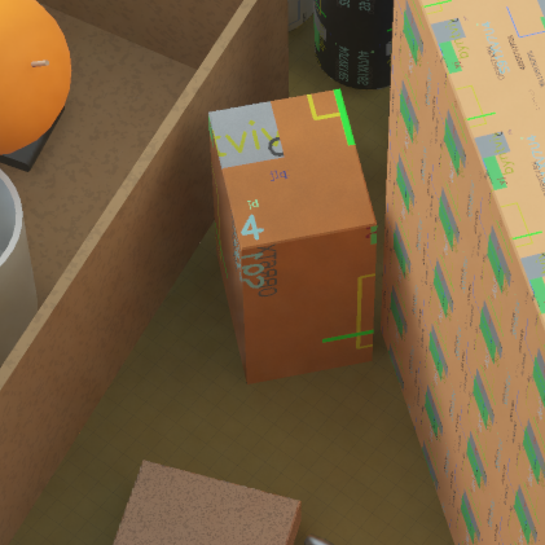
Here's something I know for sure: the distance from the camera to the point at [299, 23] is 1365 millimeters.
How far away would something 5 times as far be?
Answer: It works out to 6825 millimeters.
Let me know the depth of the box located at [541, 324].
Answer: The depth is 938 millimeters.
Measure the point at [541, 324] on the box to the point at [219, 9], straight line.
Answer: It comes to 409 millimeters.
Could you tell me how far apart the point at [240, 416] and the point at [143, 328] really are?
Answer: It comes to 65 millimeters.
